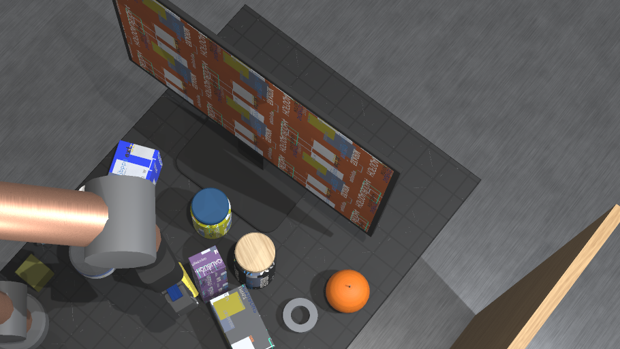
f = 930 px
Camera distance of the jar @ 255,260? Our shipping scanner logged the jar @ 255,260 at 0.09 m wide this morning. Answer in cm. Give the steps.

True size: about 9.0 cm (your figure)
Opposite edges: (234, 261), (276, 261)
Size in pixels = 276 - 234 = 42 px
Depth = focal length * true size / size in pixels = 930 * 9.0 / 42 = 199.3 cm
